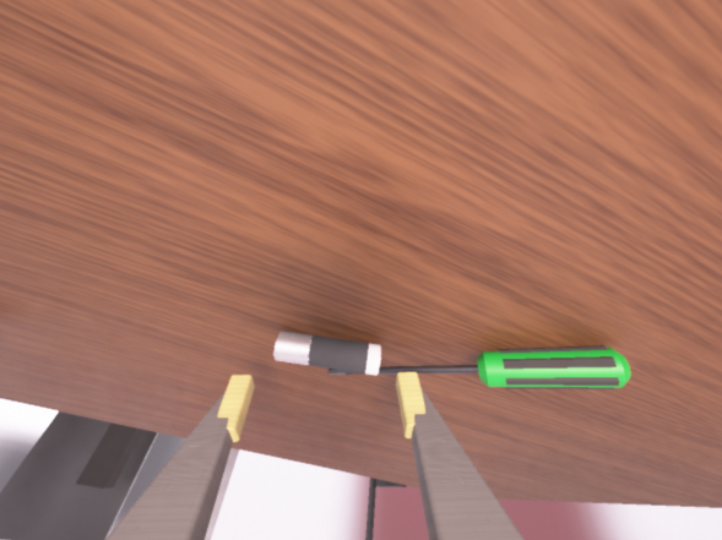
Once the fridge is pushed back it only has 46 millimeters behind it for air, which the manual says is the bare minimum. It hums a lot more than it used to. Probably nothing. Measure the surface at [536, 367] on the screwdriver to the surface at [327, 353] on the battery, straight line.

My estimate is 88 millimeters.

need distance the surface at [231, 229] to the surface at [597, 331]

Estimated: 141 millimeters.

